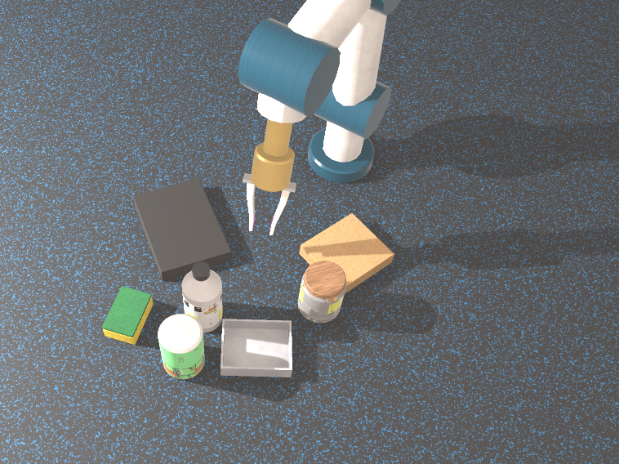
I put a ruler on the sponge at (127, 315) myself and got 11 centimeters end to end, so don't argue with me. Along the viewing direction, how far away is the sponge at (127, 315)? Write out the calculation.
Actual span = 11.0 cm (as stated)
Edges: (116, 339), (138, 290)
Span in pixels = √((138 − 116)² + (339 − 290)²) = 54 px
Focal length ≈ 670 px
Depth = focal length × actual span / span in pixels = 670 × 11.0 / 54 = 136.5 cm
